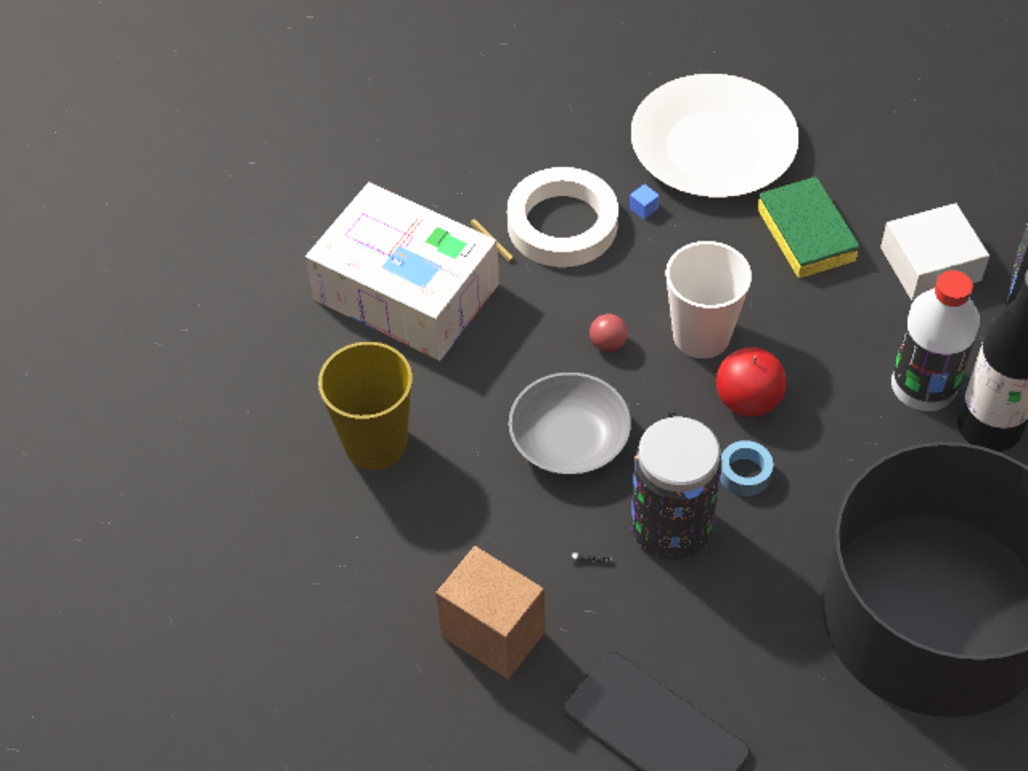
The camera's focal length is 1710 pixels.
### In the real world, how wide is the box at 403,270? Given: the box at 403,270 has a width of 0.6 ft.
0.6 ft

